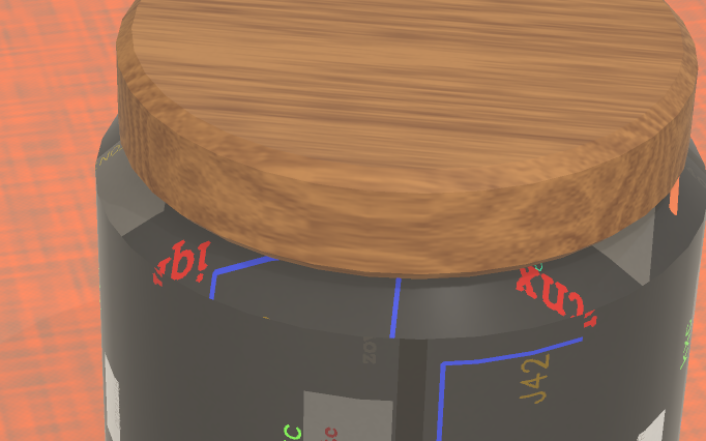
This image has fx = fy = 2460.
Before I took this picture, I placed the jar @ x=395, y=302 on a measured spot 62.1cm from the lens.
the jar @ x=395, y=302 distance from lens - 62.1cm
